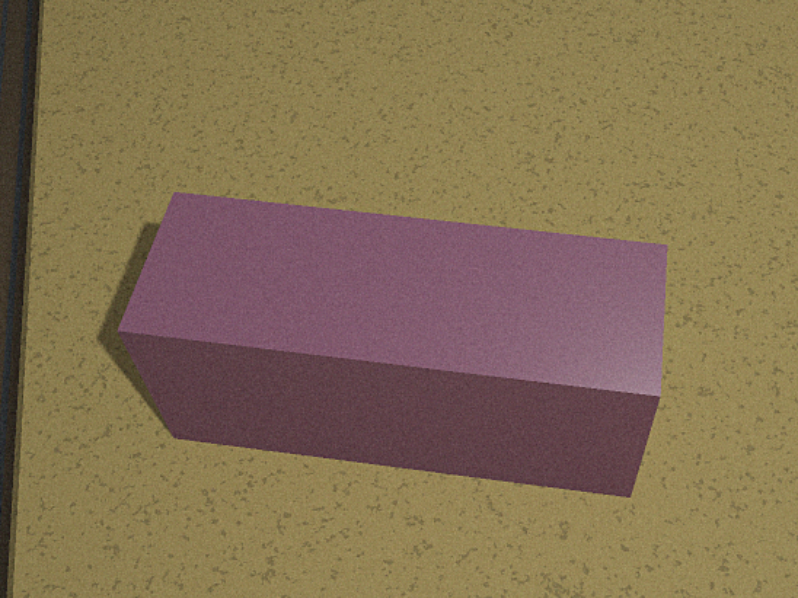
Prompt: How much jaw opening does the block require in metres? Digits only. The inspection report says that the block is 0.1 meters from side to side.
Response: 0.1

